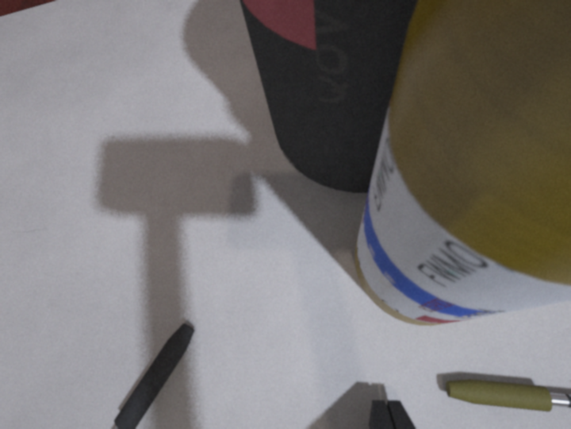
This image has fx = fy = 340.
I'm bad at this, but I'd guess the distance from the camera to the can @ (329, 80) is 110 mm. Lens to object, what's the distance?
It's about 79 mm away.

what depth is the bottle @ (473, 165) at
32 mm.

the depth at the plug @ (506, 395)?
Estimated at 100 mm.

